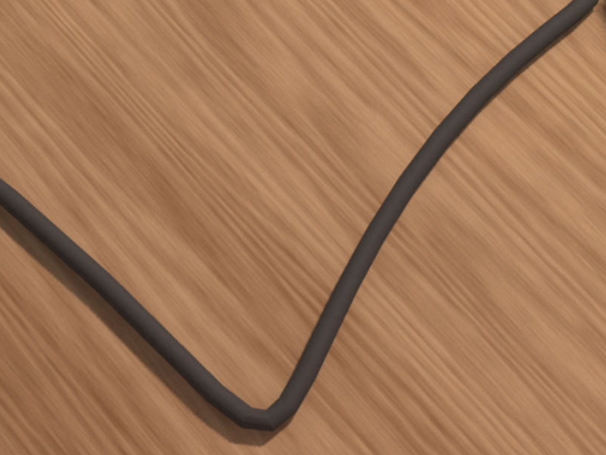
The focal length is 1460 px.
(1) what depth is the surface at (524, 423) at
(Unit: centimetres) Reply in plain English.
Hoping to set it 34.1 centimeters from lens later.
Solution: Approximately 39.5 centimeters.
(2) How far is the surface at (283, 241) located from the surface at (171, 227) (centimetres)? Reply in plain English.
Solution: It comes to 3.2 centimeters.
